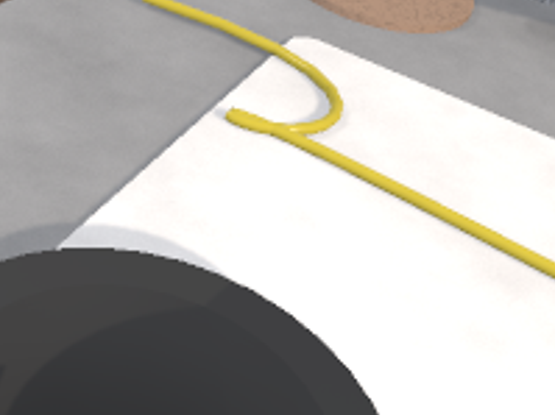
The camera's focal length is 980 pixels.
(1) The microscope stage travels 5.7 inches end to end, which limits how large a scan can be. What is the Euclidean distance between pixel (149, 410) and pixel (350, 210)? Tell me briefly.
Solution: It's about 4.8 inches.
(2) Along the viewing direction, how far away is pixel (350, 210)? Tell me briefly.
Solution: Somewhere near 13 inches.
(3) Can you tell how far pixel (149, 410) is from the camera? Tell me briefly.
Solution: Its depth is about 9 inches.
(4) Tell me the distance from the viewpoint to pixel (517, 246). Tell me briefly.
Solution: 13 inches or so.
